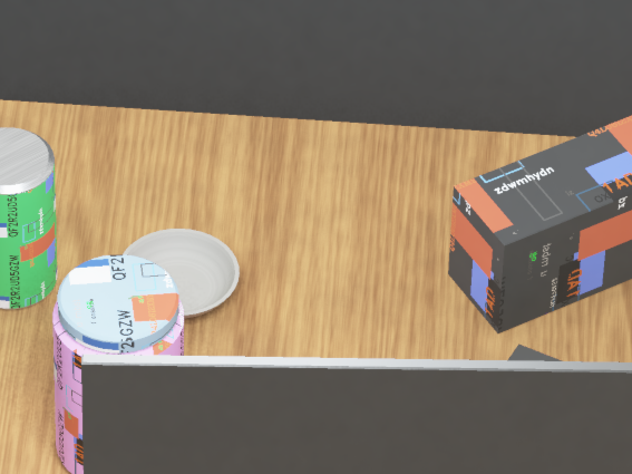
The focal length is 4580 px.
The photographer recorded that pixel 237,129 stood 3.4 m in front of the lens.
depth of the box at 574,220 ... 3.22 m
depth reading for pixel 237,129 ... 3.4 m
